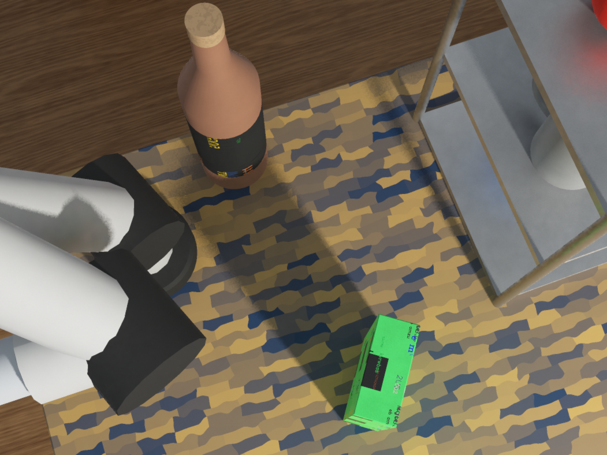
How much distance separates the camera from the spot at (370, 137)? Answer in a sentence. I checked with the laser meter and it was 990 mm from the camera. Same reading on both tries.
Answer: Relative to the camera, the spot at (370, 137) sits at a depth of 990 mm.
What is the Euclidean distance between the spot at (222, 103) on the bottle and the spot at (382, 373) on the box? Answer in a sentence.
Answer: Measured in 3D, the distance from the spot at (222, 103) on the bottle to the spot at (382, 373) on the box is 300 mm.
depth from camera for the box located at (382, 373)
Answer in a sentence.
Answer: Along the camera's viewing axis, the box located at (382, 373) is 732 mm out.
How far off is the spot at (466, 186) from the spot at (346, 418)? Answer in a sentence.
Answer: Between the spot at (346, 418) and the spot at (466, 186), the distance is 328 mm.
